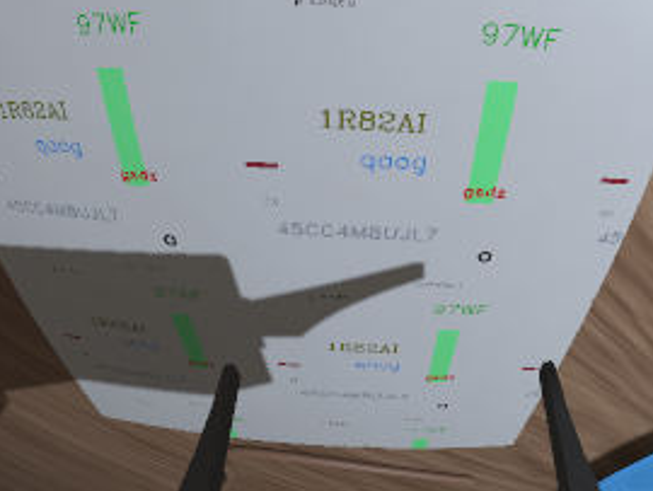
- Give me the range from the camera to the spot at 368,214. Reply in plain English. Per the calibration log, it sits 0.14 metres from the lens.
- It's 0.14 metres away.
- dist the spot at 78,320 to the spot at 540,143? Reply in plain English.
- 0.18 metres
